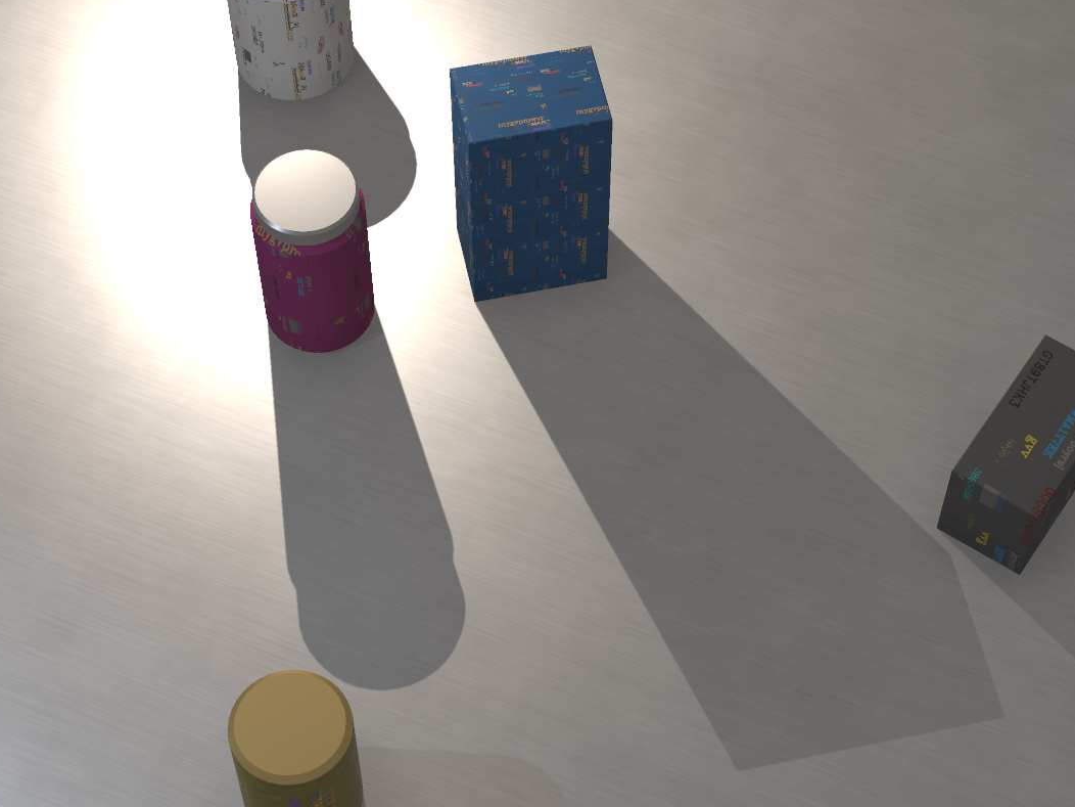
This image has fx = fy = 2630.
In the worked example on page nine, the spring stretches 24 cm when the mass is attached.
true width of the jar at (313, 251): 7 cm.
